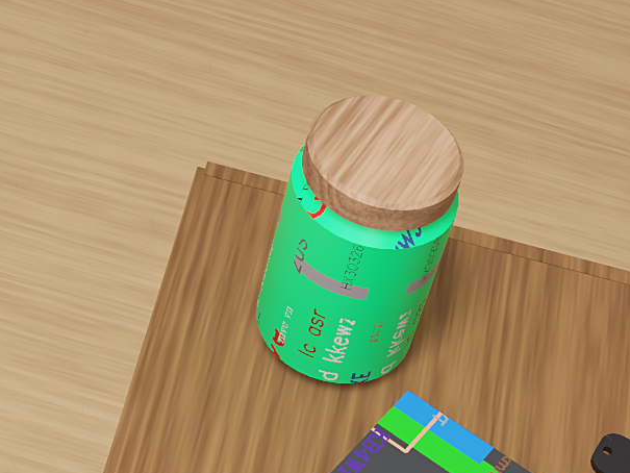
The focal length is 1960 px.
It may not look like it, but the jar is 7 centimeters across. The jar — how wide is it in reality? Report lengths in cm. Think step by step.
Actual size = 7.0 cm, as given
So the width is 7.0 cm.
